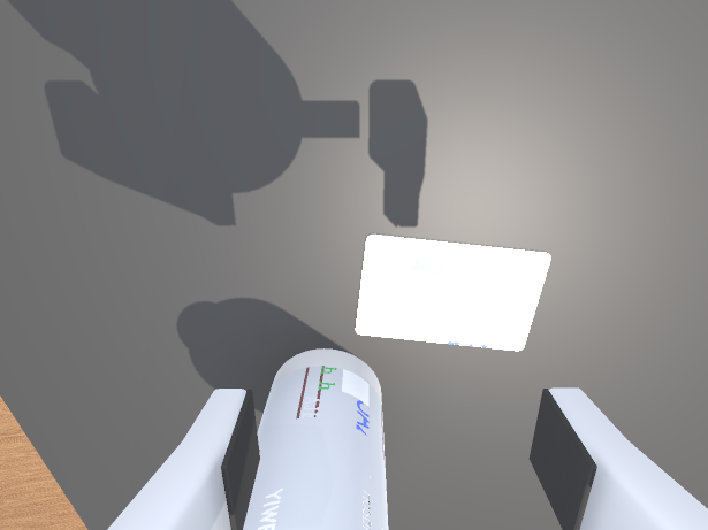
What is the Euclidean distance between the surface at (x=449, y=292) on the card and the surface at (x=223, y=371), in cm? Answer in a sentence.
I get 12.6 cm.
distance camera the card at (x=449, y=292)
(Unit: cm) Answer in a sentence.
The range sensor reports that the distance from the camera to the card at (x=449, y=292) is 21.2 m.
That 21.2 m doesn't fit this picture. I'd estimate 21.2 cm.
